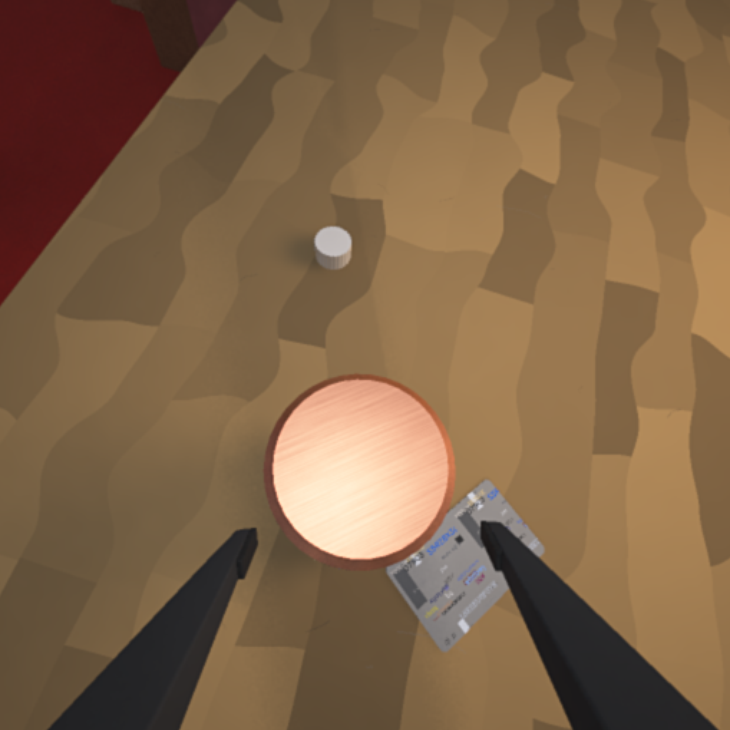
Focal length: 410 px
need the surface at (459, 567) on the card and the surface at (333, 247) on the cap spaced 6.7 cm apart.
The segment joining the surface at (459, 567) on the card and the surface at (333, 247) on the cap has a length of 22.9 cm.
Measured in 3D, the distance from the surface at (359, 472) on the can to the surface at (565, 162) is 37.5 cm.
